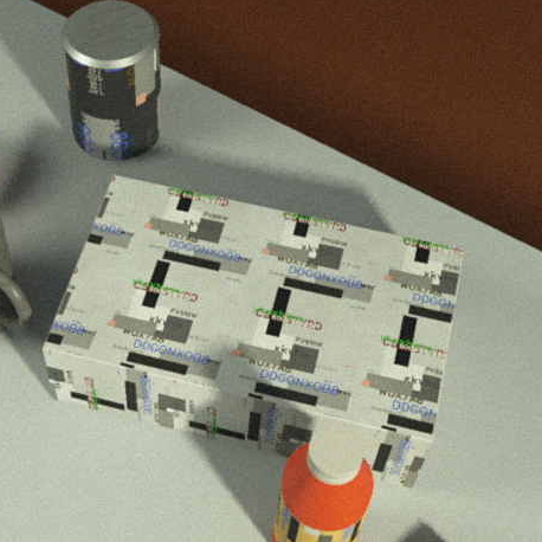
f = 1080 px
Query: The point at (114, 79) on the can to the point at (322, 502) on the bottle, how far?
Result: 364 millimeters.
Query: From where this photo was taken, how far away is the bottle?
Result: 605 millimeters.
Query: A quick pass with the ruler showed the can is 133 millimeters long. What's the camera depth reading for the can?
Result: 855 millimeters.
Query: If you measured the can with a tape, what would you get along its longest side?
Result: 133 millimeters.
